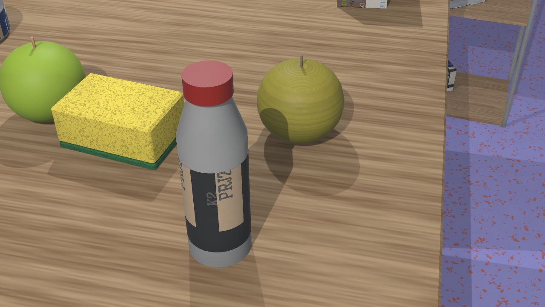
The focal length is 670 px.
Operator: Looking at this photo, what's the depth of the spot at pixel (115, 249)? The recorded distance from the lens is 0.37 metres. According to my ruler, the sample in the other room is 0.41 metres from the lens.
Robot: 0.37 metres.
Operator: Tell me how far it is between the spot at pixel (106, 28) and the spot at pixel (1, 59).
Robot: It comes to 0.09 metres.
